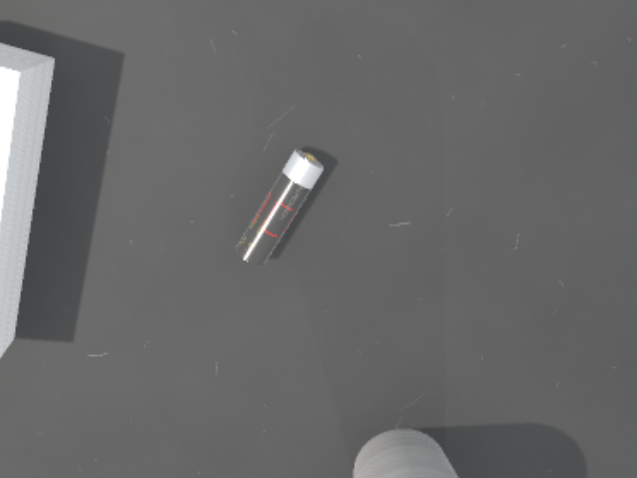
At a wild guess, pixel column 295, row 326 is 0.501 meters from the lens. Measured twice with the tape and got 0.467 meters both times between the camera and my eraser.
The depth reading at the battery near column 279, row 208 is 0.325 meters.
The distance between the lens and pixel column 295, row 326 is 0.358 meters.
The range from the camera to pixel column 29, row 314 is 0.35 meters.
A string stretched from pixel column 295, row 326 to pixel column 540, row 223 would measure 0.119 meters.
